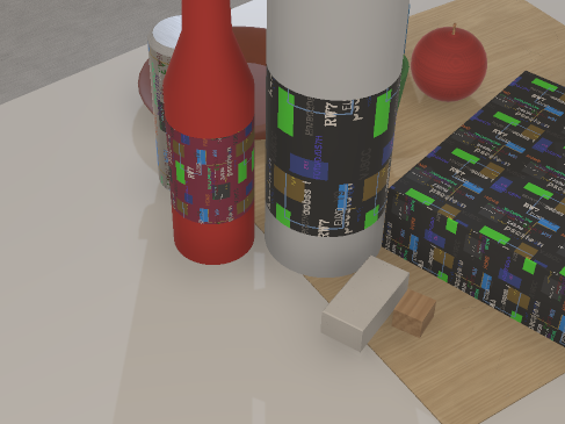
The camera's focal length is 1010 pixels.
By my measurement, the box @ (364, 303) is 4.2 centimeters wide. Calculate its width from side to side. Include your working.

True size ≈ 4.2 cm (your figure)
There's nothing to calculate: the width is 4.2 cm.
